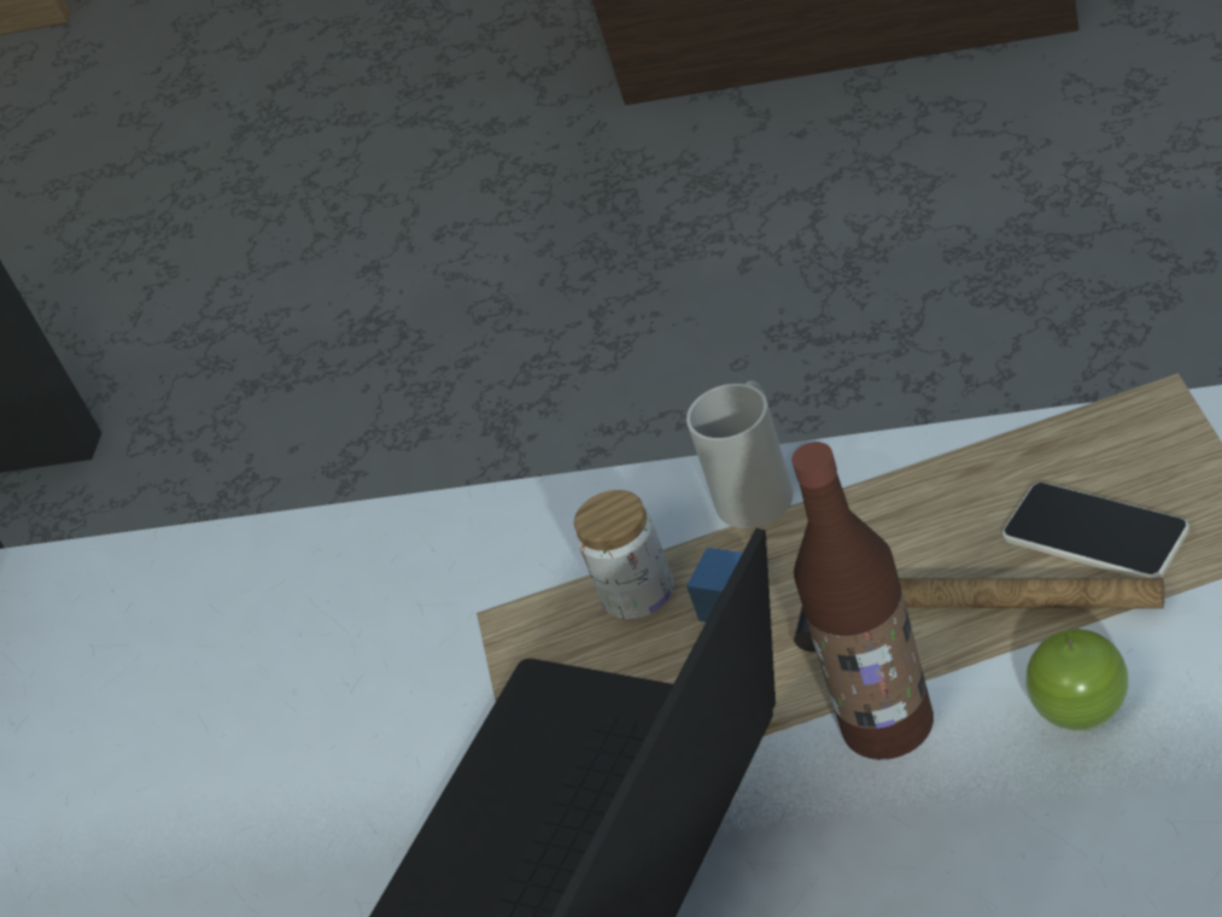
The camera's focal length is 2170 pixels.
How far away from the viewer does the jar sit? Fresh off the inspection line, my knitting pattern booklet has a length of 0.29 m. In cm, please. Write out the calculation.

Real size: about 11.3 cm
Endpoints: (600, 494), (645, 615)
Size in pixels = sqrt((645 - 600)^2 + (615 - 494)^2) = 129 px
Depth = focal length * real size / size in pixels = 2170 * 11.3 / 129 = 190.1 cm
